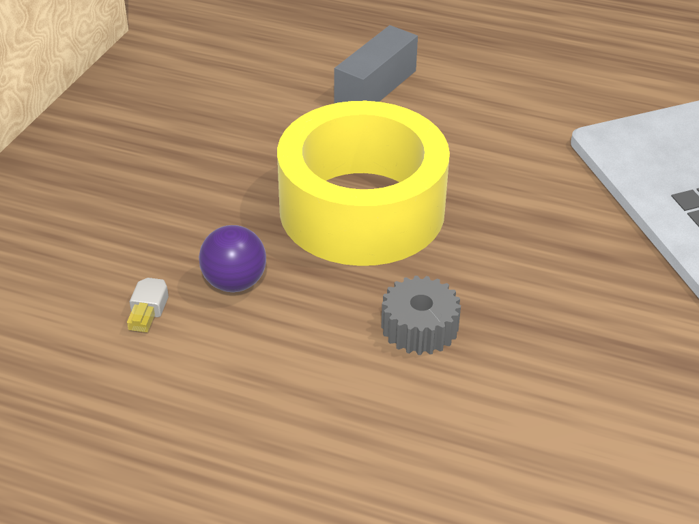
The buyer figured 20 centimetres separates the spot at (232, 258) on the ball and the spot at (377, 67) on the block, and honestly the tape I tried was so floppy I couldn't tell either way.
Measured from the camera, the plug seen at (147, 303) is 68 centimetres away.
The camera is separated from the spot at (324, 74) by 87 centimetres.
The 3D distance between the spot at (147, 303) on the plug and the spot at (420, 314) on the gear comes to 16 centimetres.
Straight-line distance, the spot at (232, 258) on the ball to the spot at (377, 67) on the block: 22 centimetres.
